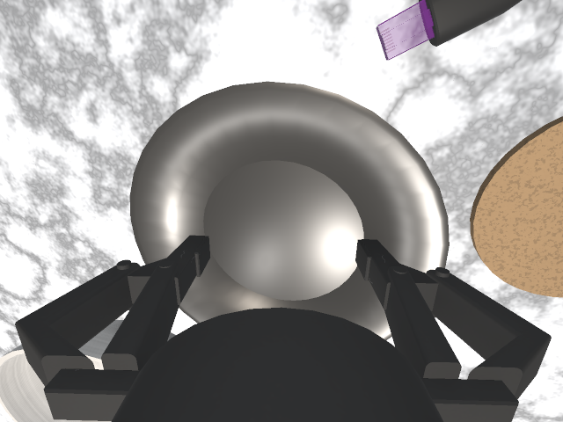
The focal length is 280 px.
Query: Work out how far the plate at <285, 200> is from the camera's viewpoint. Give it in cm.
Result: ~13.7 centimetres
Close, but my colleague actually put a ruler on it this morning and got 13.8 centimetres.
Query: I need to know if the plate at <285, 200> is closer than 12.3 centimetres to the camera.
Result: No
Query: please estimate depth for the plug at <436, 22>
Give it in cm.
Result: ~8.9 centimetres
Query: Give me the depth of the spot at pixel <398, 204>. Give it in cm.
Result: ~11.9 centimetres
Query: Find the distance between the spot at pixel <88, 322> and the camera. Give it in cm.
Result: ~8.7 centimetres
